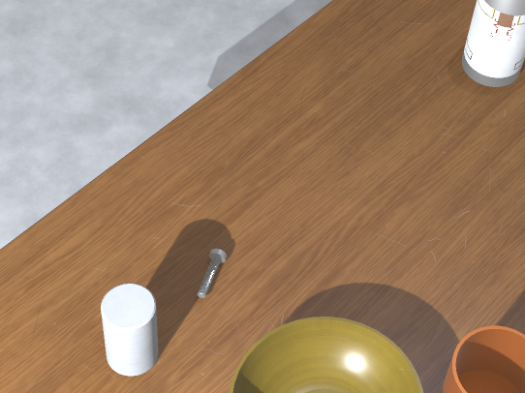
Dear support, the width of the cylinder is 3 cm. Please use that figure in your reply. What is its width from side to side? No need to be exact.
3 cm
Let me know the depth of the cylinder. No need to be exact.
72 cm
